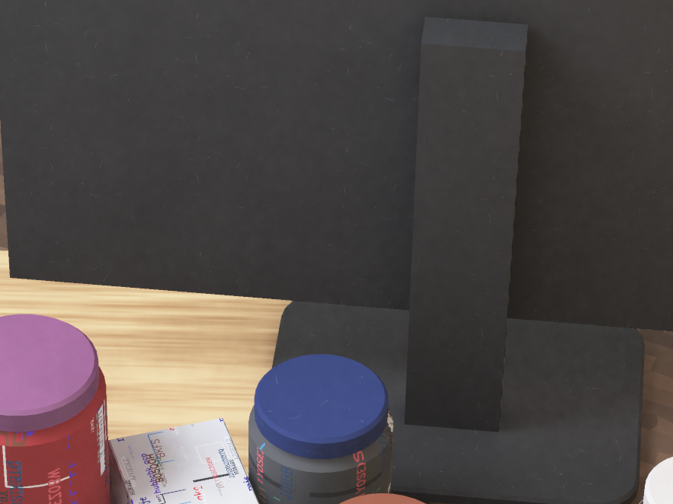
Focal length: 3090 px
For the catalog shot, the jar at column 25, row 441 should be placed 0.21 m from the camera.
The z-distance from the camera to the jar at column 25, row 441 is 1.59 m.
